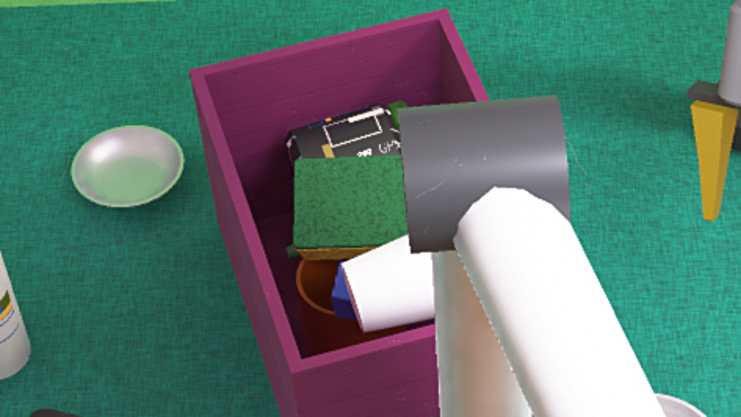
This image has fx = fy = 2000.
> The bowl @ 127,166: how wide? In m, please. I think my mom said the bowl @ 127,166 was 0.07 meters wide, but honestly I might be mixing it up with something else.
approximately 0.09 meters
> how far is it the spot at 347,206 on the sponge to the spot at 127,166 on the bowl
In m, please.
approximately 0.29 meters
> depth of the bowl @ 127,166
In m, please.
approximately 1.65 meters
